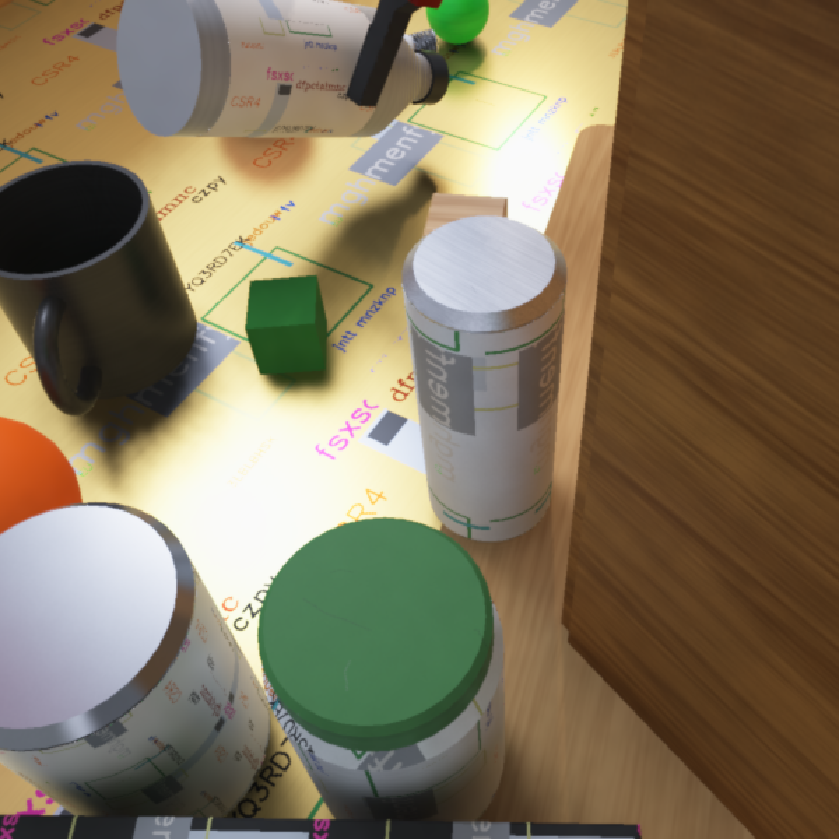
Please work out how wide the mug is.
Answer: 77 millimetres.
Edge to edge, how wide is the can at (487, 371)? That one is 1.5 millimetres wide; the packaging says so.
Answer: 1.5 millimetres can't be right. It looks like about 49 millimetres.
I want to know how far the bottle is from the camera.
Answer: 404 millimetres.
